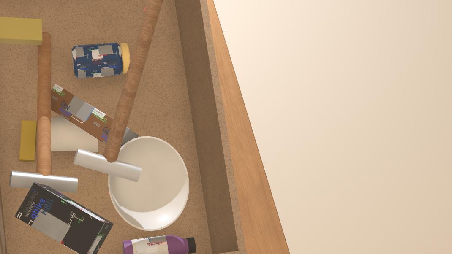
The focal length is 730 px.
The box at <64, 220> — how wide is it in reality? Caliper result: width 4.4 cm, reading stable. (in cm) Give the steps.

Actual size = 4.4 cm (from the question)
There's nothing to calculate: the width is 4.4 cm.
